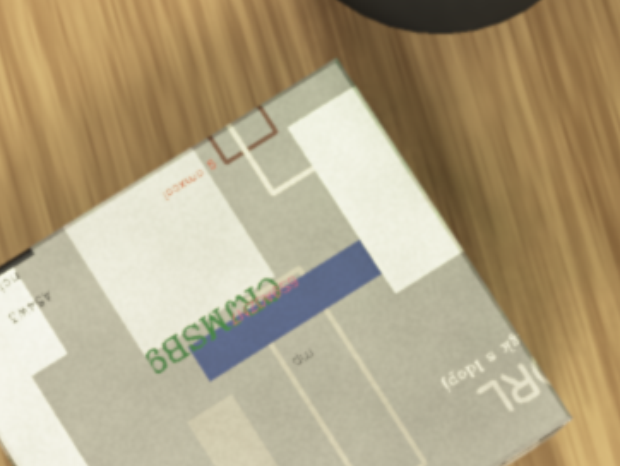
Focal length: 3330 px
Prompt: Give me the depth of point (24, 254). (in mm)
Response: Around 564 millimeters.

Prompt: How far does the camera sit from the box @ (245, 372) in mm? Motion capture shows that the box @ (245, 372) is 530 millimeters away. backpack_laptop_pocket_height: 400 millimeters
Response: 530 millimeters.

